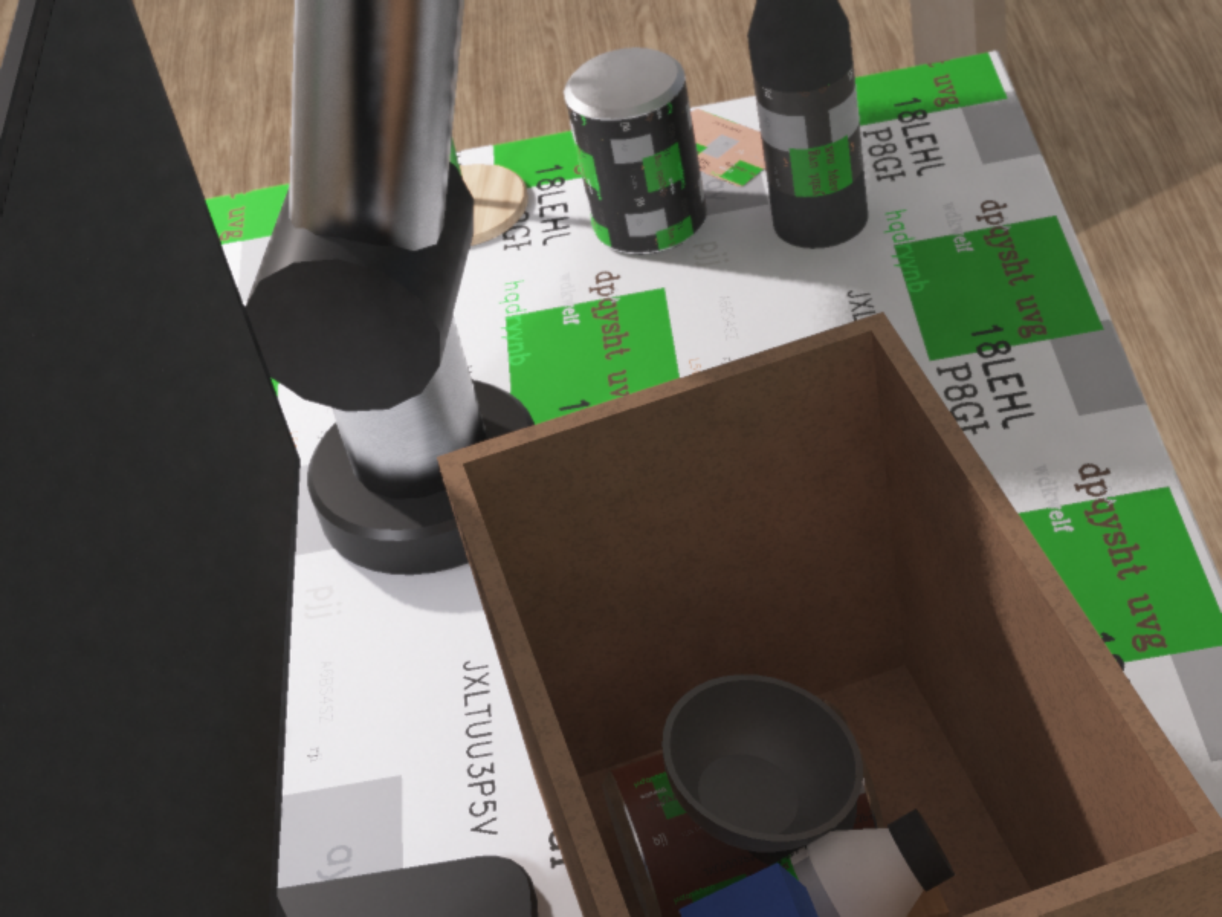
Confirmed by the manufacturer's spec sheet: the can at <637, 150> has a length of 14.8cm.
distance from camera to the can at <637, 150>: 145.1cm.
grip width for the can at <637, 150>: 8.5cm.
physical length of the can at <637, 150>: 14.8cm.
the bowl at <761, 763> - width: 9.7cm.
